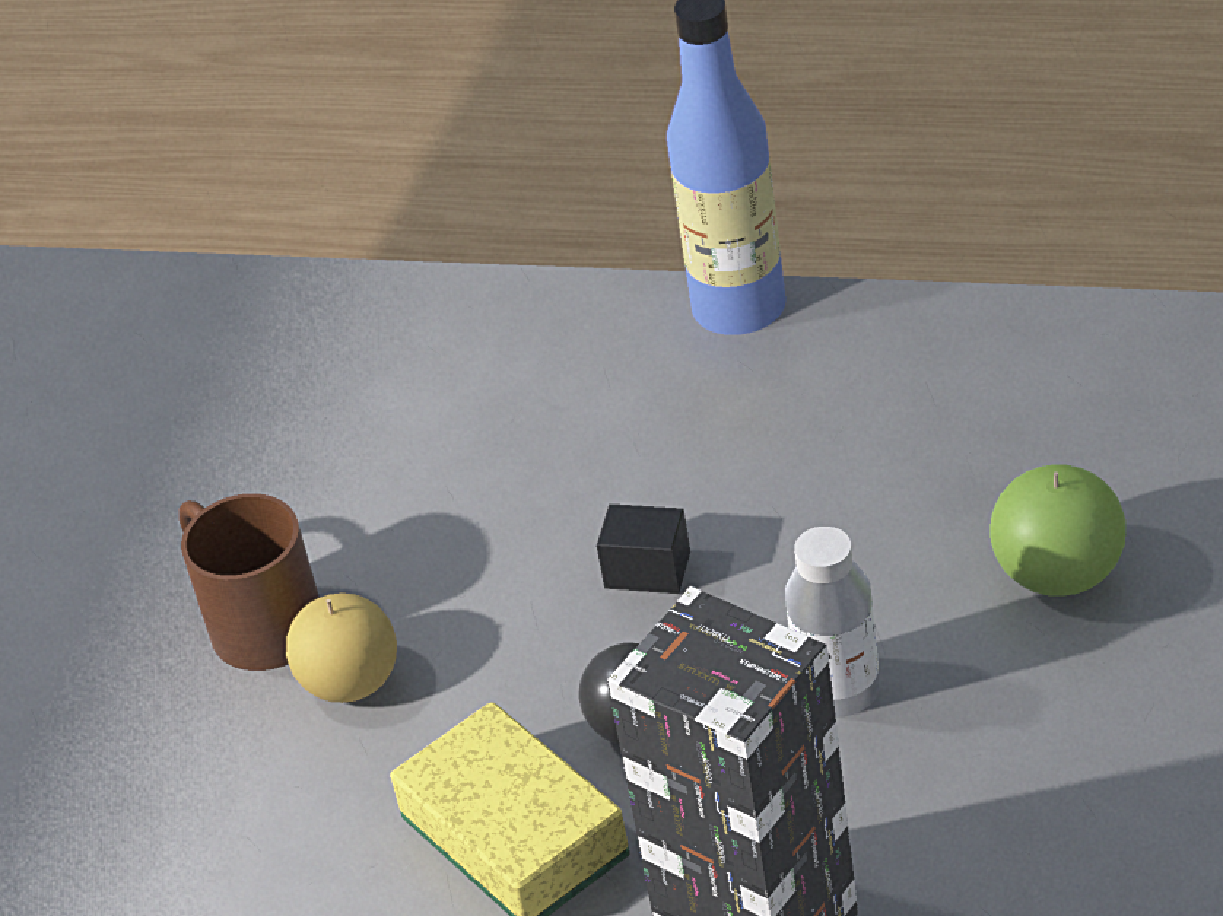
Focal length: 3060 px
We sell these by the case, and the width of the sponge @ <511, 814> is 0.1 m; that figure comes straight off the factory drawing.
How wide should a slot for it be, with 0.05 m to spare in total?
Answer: 0.15 m.
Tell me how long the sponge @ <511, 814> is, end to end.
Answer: 0.15 m.
